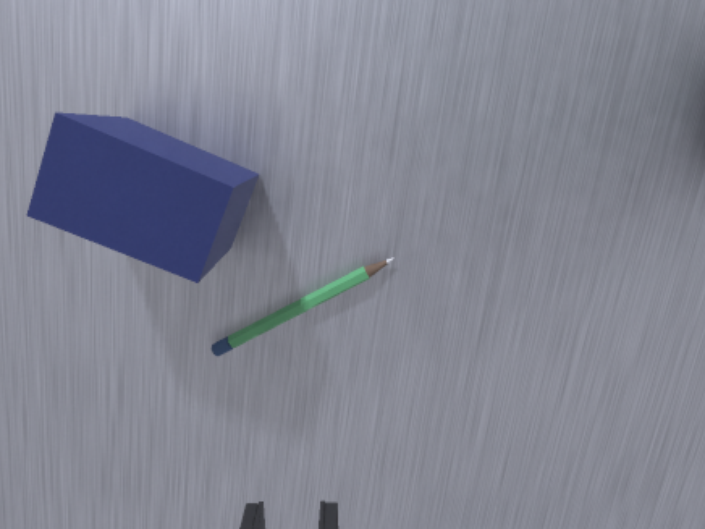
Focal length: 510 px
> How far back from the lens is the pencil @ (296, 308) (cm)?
~26.6 cm
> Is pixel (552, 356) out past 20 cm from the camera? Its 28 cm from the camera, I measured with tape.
yep
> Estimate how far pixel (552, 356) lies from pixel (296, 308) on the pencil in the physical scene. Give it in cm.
~14.3 cm
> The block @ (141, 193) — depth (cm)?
~19 cm
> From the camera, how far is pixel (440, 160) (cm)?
~25.2 cm
